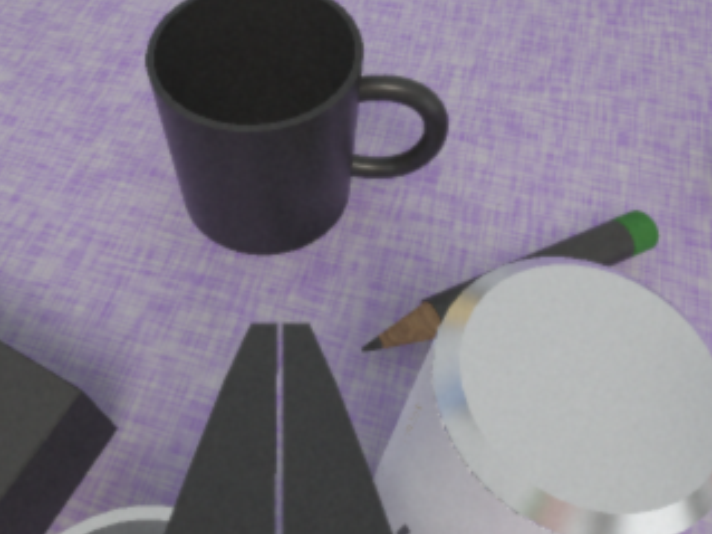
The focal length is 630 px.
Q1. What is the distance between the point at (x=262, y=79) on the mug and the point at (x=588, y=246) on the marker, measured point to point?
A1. around 15.9 cm

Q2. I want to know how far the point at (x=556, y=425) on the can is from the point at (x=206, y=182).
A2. around 16.6 cm

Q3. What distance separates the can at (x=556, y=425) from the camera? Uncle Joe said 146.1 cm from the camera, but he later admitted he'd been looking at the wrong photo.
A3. around 11.2 cm

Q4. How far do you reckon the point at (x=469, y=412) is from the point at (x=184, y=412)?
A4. around 15.9 cm

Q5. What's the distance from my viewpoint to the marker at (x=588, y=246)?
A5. around 27 cm

